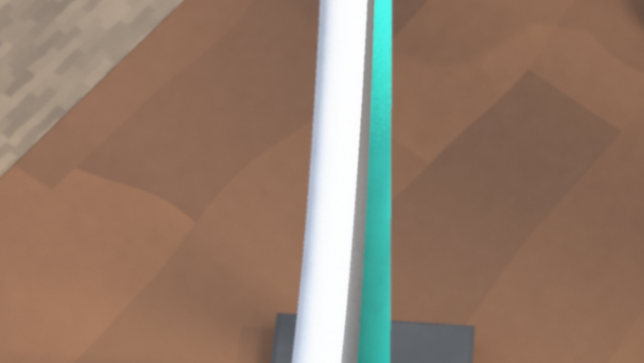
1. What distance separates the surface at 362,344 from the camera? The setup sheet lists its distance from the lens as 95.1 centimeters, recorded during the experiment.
95.1 centimeters
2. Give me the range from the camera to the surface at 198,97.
110.3 centimeters
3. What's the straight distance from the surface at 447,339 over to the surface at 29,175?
23.3 centimeters
